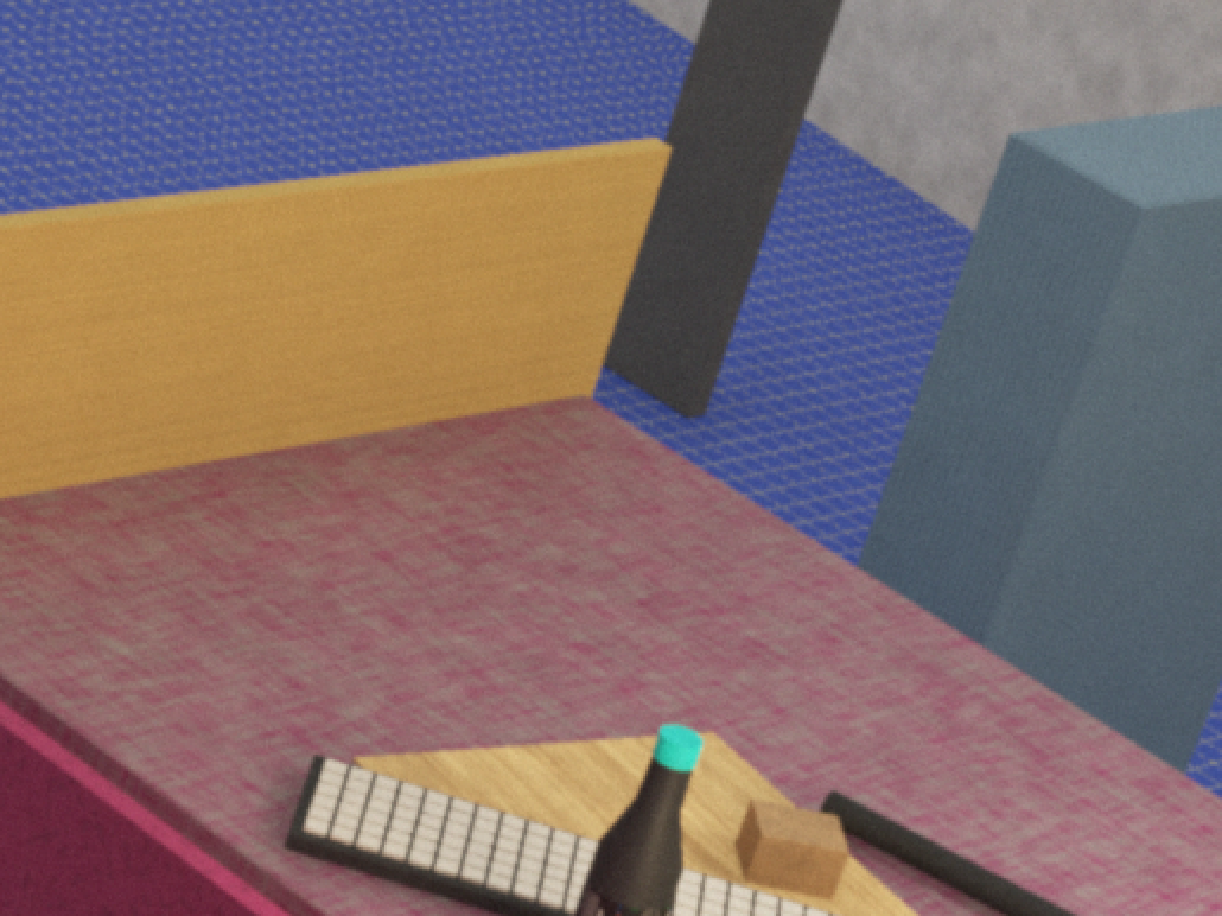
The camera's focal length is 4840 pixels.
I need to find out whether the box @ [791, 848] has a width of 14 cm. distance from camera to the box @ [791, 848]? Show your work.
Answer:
Physical size ≈ 8.2 cm
Edges: (736, 837), (846, 860)
Apparent size = sqrt((846 - 736)^2 + (860 - 837)^2) = 112 px
Distance = focal length * physical size / apparent size = 4840 * 8.2 / 112 = 354.4 cm
